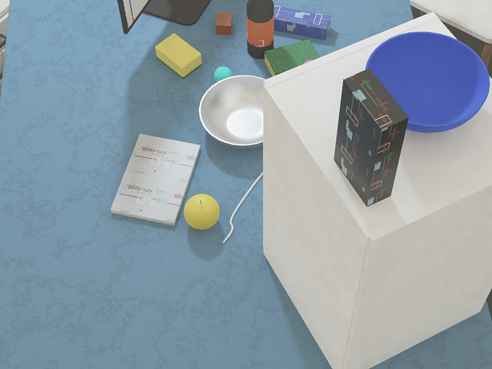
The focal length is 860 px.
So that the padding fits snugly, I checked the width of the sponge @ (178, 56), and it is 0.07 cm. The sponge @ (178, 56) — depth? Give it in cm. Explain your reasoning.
0.07 cm can't be right, so I'll go by the picture.
True span: about 6.9 cm
Opposite edges: (168, 68), (188, 43)
Span in pixels = sqrt((188 - 168)^2 + (68 - 43)^2) = 32 px
Distance from the camera = focal length * true span / span in pixels = 860 * 6.9 / 32 = 185.4 cm
